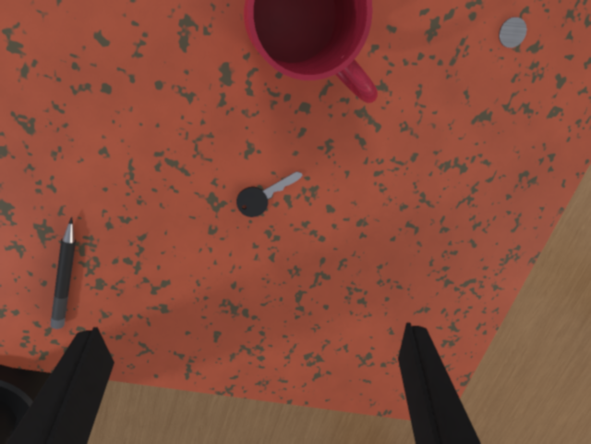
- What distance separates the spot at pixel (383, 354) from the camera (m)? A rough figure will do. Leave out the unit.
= 0.46
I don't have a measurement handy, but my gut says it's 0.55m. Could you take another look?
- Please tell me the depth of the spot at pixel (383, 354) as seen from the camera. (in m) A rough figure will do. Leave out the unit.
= 0.46
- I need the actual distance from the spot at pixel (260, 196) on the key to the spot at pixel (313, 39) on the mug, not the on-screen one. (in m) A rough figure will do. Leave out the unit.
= 0.13
